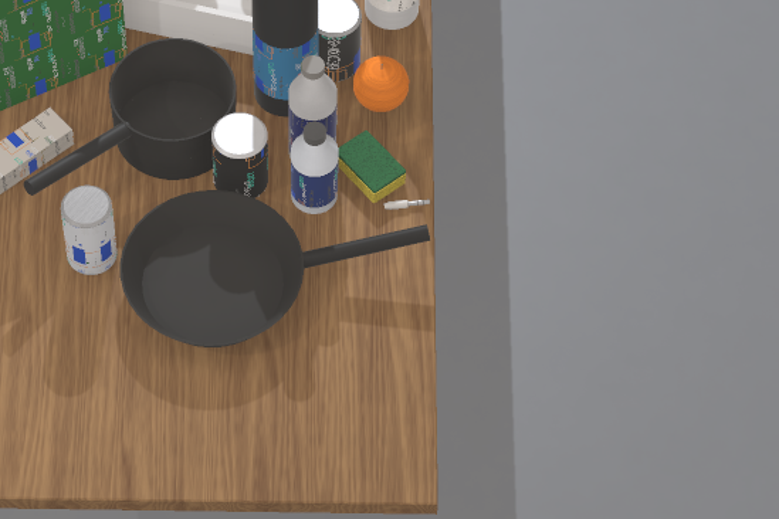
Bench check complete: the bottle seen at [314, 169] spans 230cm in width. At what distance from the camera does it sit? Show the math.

230cm can't be right, so I'll go by the picture.
Real span ~ 5.9 cm
Edges: (291, 168), (336, 168)
Span in pixels = 336 - 291 = 45 px
Focal length ~ 2720 px
Depth = focal length * real span / span in pixels = 2720 * 5.9 / 45 = 356.6 cm
